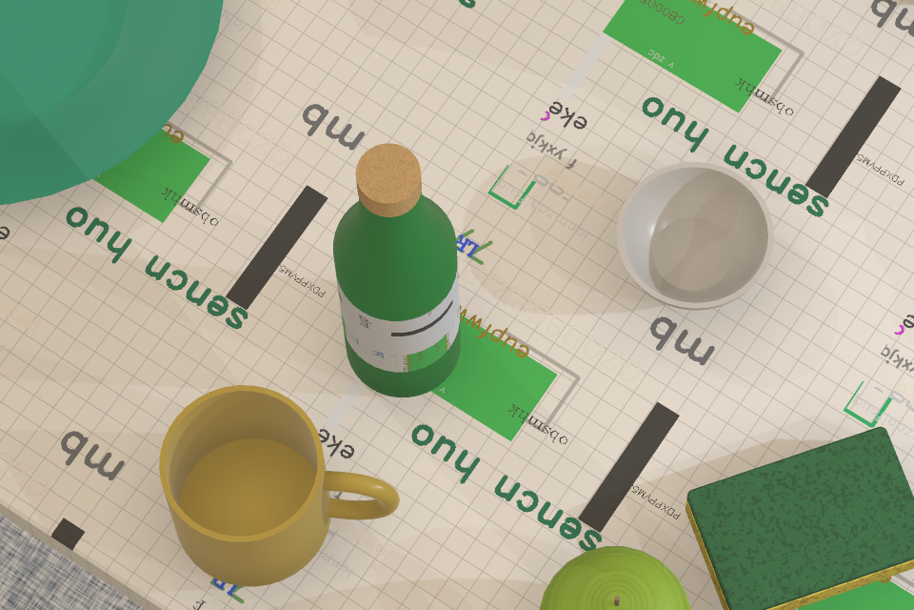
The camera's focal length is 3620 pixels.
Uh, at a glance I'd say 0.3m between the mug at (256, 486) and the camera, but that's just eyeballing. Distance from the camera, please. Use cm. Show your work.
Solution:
True size: about 8.3 cm
Edges: (176, 529), (319, 440)
Size in pixels = sqrt((319 - 176)^2 + (529 - 440)^2) = 168 px
Depth = focal length * true size / size in pixels = 3620 * 8.3 / 168 = 178.8 cm
